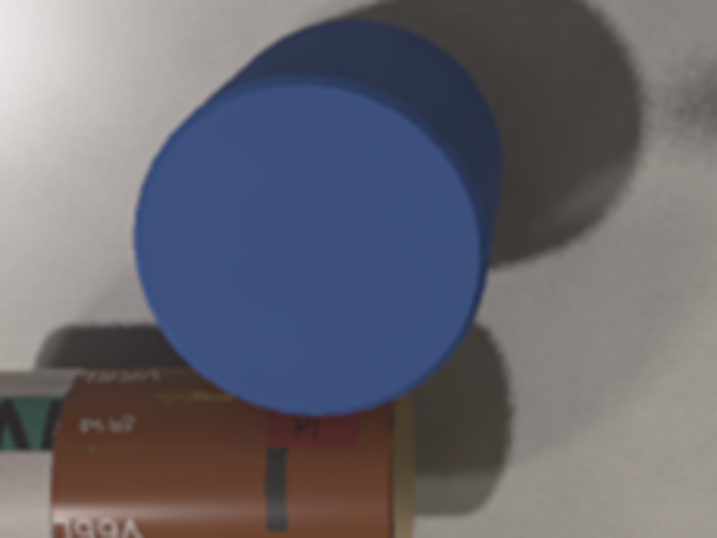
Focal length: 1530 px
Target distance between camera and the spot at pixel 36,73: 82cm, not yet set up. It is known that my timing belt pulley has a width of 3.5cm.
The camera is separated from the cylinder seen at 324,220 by 18.3cm.
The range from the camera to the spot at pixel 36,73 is 22.9cm.
